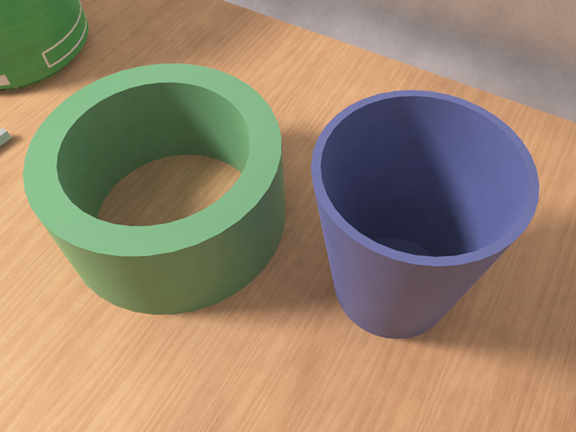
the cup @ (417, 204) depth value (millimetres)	226
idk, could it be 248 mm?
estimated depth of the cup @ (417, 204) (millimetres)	226
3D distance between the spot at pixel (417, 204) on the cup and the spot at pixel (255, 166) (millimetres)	70
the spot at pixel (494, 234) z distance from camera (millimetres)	185
